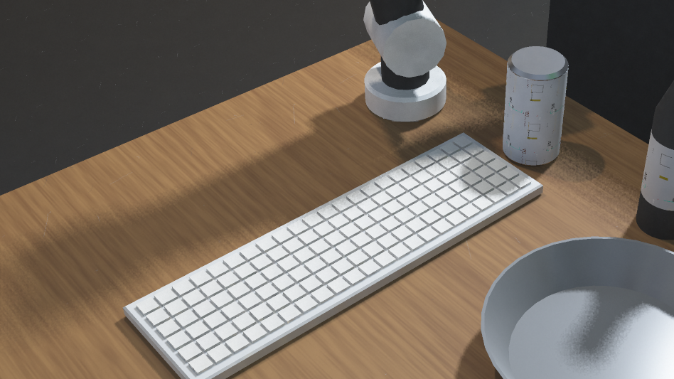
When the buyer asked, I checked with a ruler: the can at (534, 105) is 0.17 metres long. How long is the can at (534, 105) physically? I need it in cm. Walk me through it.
Actual span = 17.0 cm, as given
So the length is 17.0 cm.
